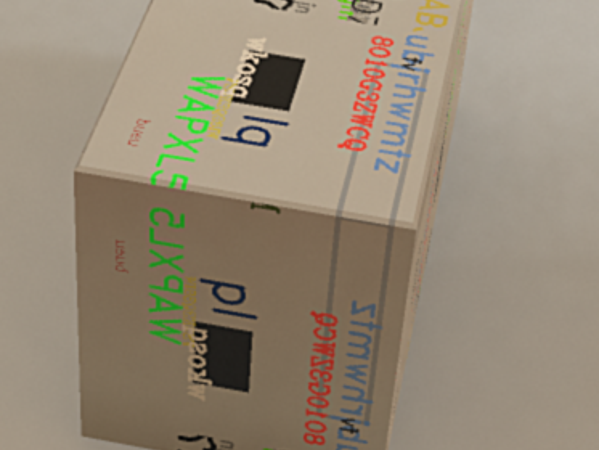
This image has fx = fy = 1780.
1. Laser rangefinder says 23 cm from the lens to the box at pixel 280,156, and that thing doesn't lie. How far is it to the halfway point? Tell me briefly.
It works out to 11.5 cm.
